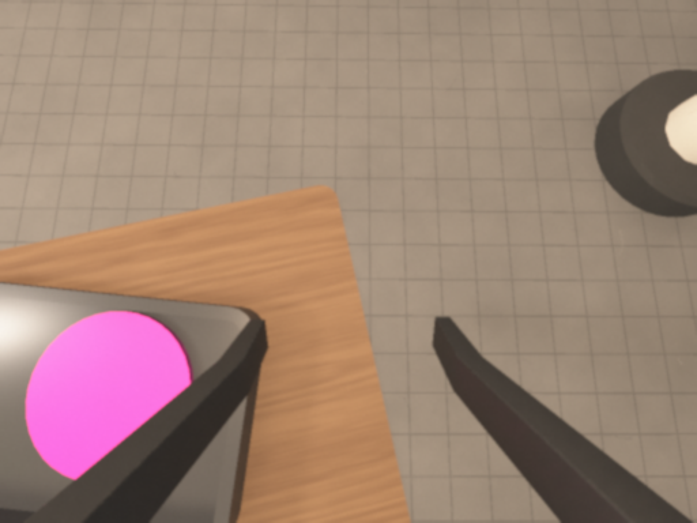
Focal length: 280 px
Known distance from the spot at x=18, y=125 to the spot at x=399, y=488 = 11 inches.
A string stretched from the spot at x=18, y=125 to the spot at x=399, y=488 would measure 11 inches.
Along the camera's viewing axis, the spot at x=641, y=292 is 5.8 inches out.
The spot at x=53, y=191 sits 6 inches from the camera.
